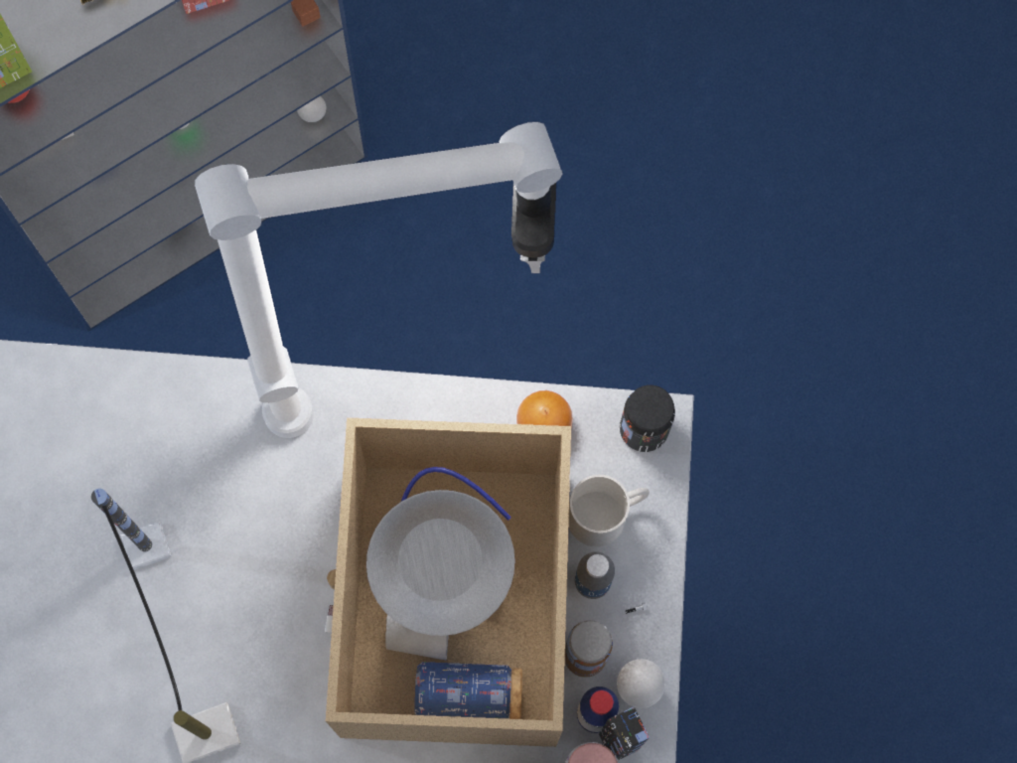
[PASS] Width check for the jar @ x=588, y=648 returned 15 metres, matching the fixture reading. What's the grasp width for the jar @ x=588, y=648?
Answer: Roughly 0.06 metres. The 15 metres figure must have the wrong number or unit.
